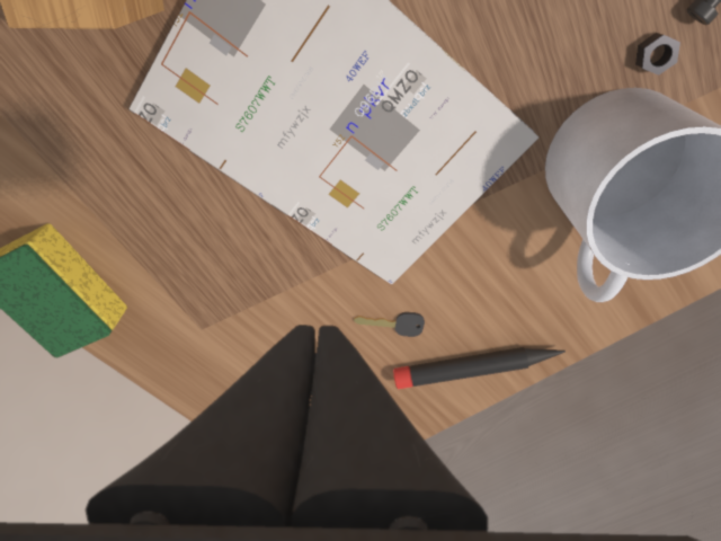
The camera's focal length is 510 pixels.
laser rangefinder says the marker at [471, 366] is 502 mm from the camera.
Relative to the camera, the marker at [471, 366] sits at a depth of 502 mm.
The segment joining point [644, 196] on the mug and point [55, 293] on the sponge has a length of 491 mm.
